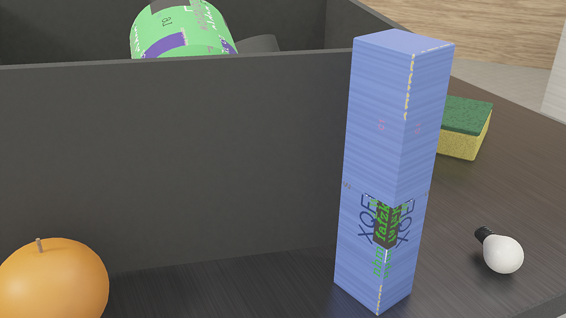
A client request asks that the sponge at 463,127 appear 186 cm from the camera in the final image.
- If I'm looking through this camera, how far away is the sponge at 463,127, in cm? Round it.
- 56 cm, roughly.
